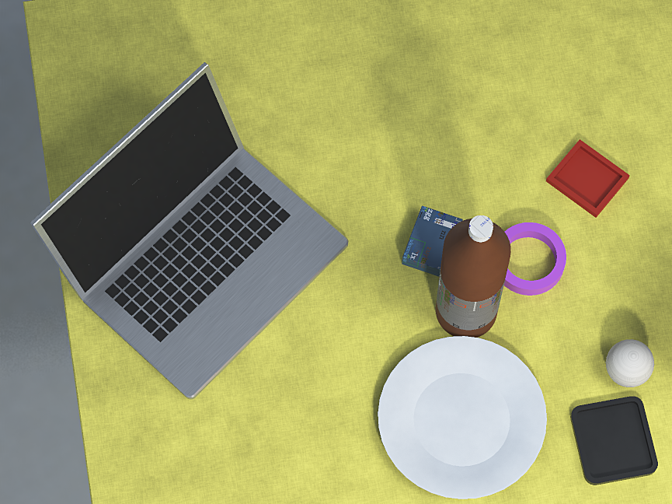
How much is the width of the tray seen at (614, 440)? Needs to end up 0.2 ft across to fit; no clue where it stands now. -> 0.3 ft
